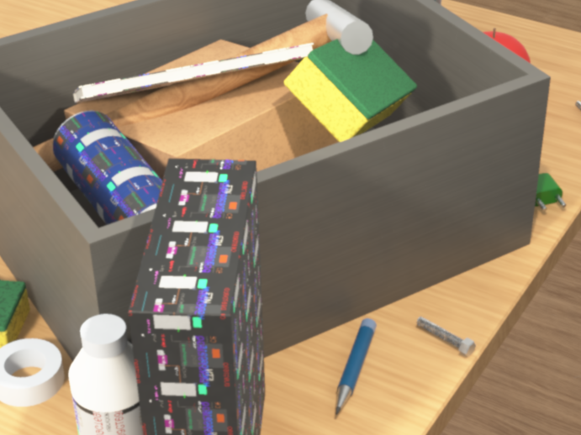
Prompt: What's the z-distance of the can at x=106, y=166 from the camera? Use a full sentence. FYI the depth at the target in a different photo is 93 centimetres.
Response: The can at x=106, y=166 has a depth from the camera of 95.5 centimetres.

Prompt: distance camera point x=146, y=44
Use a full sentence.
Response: Along the camera's viewing axis, point x=146, y=44 is 114.3 centimetres out.

